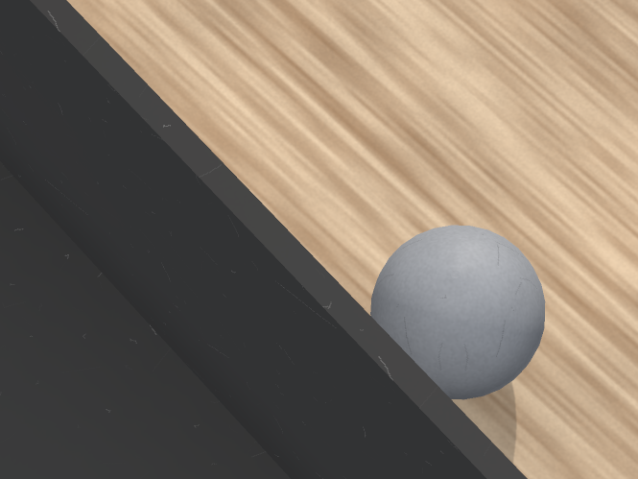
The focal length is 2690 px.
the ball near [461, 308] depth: 0.508 metres.
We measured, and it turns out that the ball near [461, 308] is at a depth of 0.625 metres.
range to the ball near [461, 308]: 0.625 metres.
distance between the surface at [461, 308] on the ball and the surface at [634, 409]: 0.058 metres.
